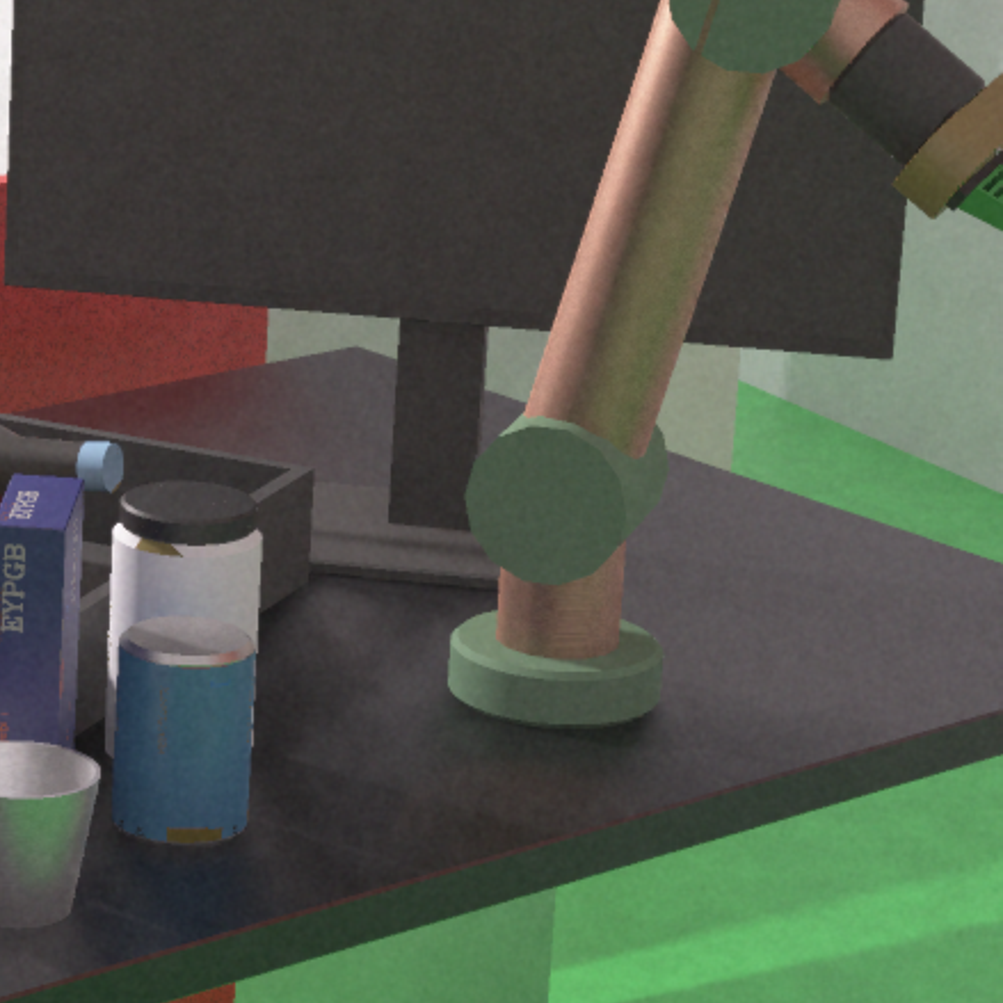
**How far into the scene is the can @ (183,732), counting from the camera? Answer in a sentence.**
The range from the camera to the can @ (183,732) is 8.5 ft.

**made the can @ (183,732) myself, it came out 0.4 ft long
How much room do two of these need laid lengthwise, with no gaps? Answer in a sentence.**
That comes to 0.8 ft.

